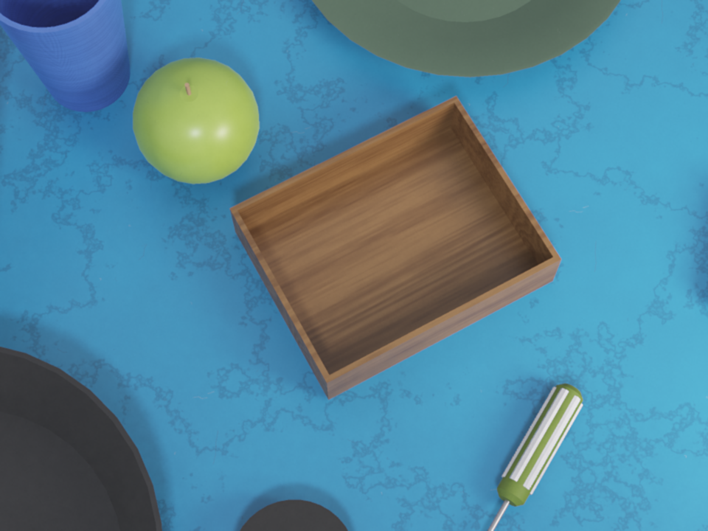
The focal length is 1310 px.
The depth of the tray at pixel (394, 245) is 77.2 cm.
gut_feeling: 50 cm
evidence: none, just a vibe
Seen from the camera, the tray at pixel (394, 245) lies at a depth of 77.2 cm.
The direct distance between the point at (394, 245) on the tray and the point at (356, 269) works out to 2.7 cm.
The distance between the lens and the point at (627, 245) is 77.4 cm.
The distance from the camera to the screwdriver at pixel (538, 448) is 71.4 cm.
